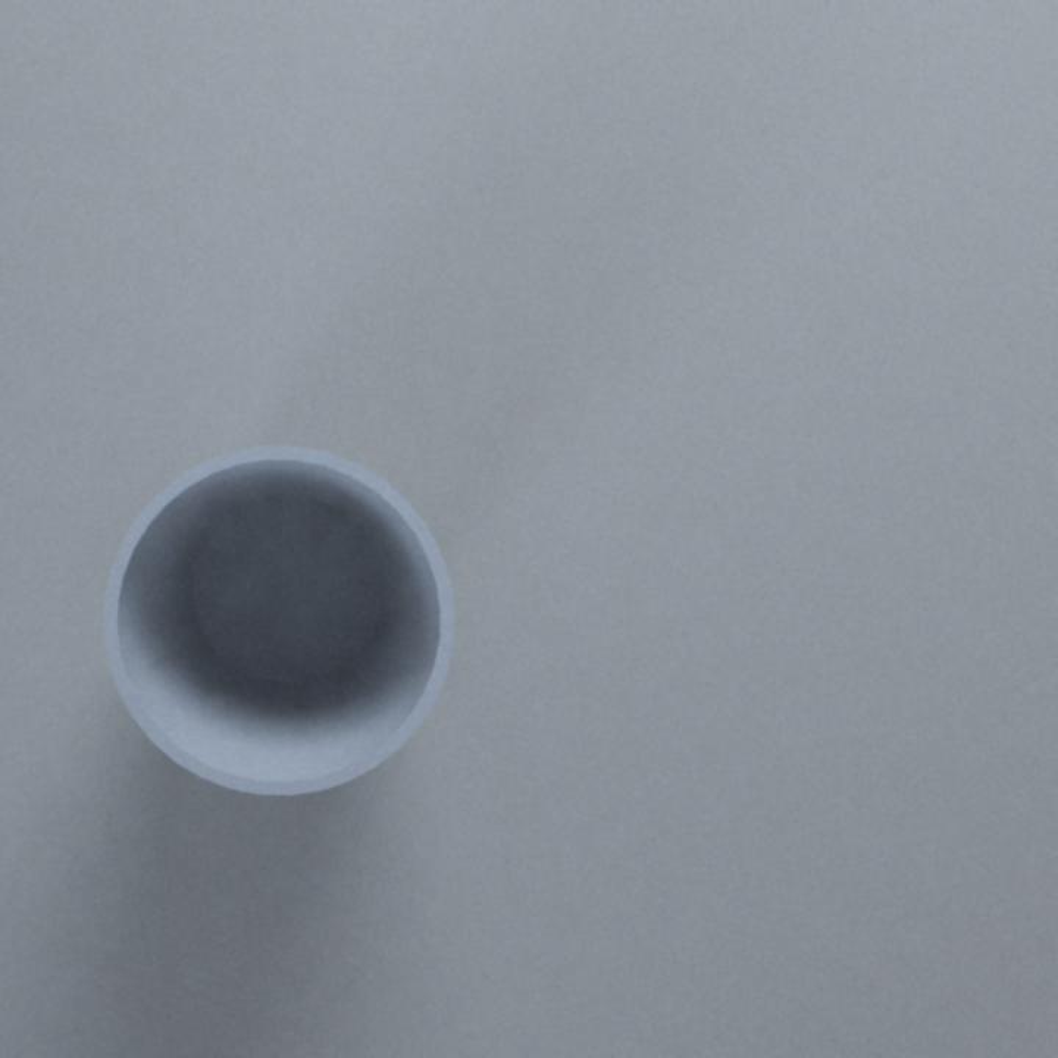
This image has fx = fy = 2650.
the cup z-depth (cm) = 64.7
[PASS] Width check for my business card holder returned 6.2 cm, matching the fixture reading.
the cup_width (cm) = 7.4
